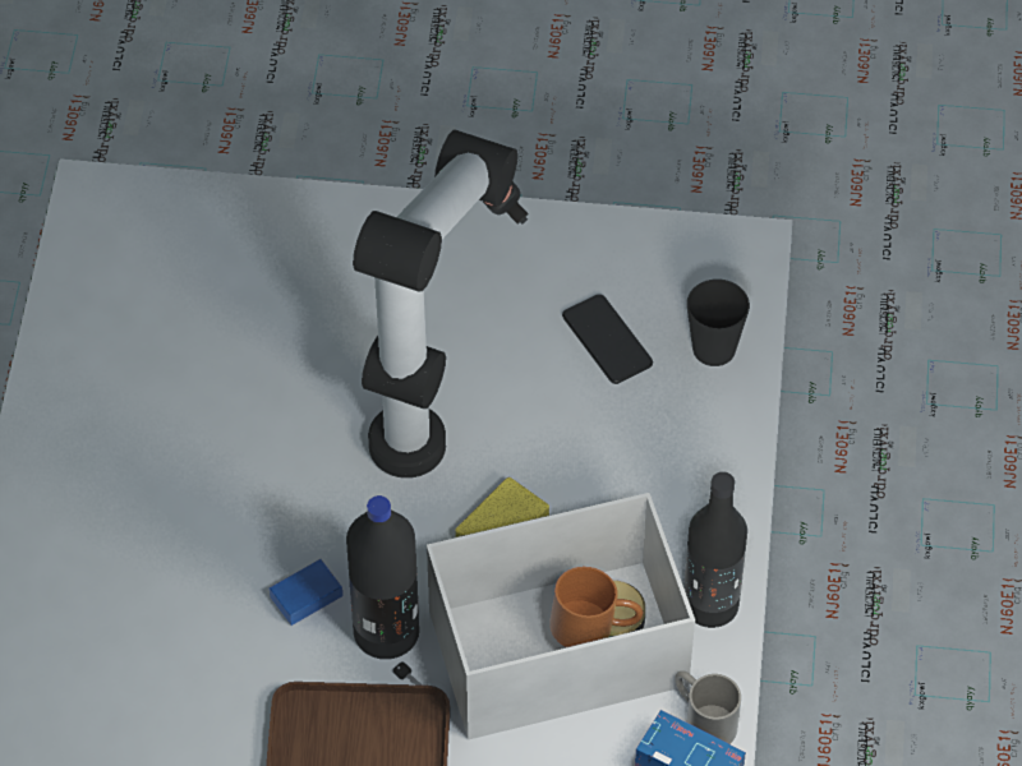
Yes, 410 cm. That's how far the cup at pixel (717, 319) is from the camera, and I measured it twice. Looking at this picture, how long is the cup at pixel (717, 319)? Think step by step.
Depth ≈ 410.0 cm (from the question)
Edge pixels: (717, 280), (717, 365)
Span in pixels = 365 - 280 = 85 px
Focal length ≈ 3290 px
Physical span = depth · span in pixels / focal length = 410.0 · 85 / 3290 = 10.6 cm
